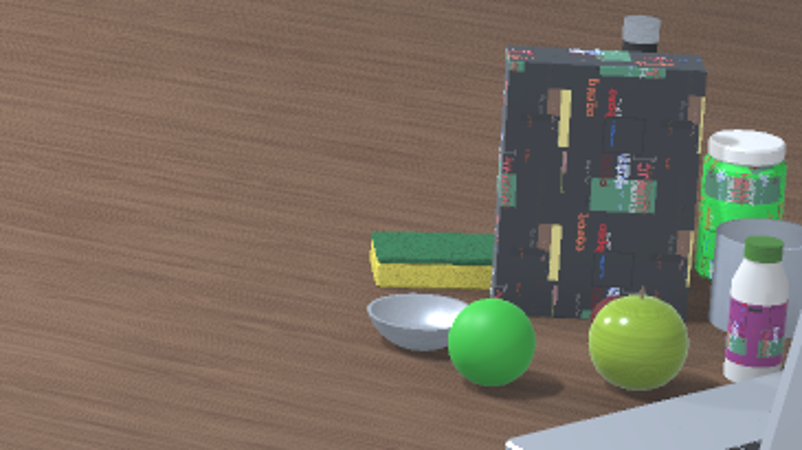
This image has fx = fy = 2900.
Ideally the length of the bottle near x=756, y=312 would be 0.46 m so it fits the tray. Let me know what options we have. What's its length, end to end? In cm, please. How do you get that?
Depth ~ 222.9 cm
Endpoints: (752, 378), (764, 236)
Apparent size = sqrt((764 - 752)**2 + (378 - 236)**2) = 143 px
Physical size = depth * apparent size / focal length = 222.9 * 143 / 2900 = 11.0 cm
